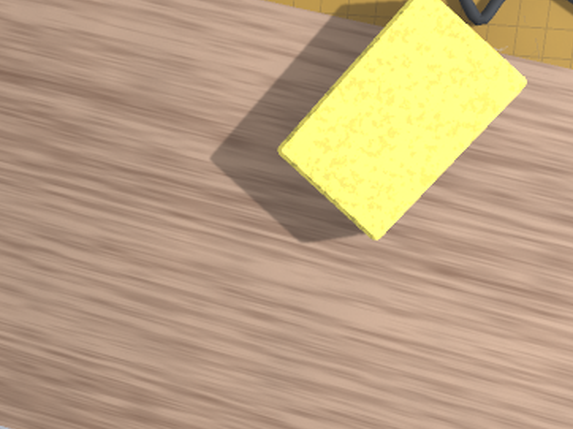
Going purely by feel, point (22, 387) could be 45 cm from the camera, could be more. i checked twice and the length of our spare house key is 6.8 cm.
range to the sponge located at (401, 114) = 33 cm
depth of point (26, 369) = 39 cm
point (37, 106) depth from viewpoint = 37 cm
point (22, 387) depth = 39 cm
